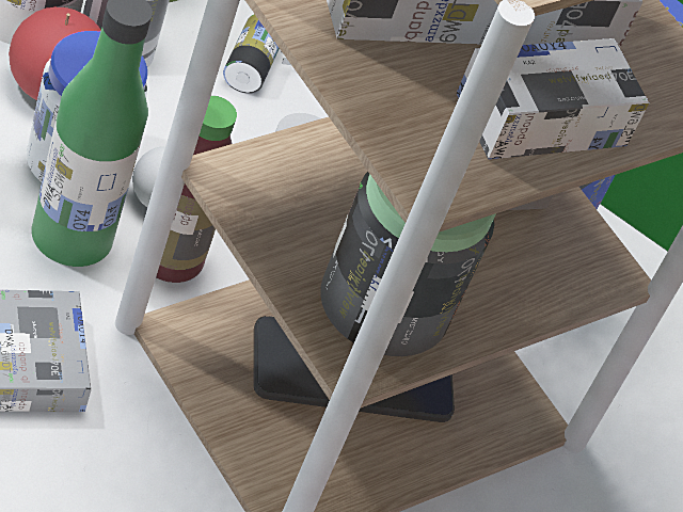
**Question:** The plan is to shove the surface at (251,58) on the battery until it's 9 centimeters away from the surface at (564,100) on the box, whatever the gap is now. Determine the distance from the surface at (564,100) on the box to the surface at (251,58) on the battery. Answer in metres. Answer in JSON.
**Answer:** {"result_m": 0.51}

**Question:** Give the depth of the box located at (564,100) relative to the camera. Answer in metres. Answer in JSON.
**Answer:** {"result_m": 1.25}

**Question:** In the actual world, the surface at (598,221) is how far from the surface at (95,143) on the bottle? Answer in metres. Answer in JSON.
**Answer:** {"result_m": 0.34}

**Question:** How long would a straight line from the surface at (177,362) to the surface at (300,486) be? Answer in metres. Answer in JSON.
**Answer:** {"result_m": 0.19}

